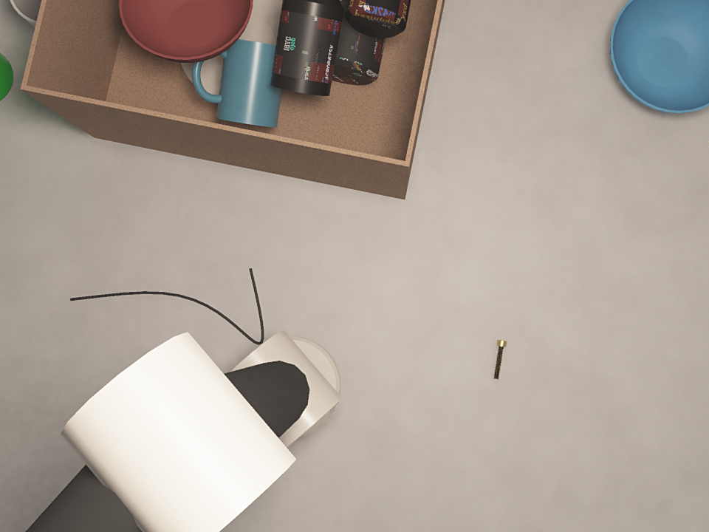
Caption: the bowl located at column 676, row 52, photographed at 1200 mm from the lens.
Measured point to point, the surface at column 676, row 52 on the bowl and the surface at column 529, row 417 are 550 mm apart.
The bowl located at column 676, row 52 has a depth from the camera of 1200 mm.
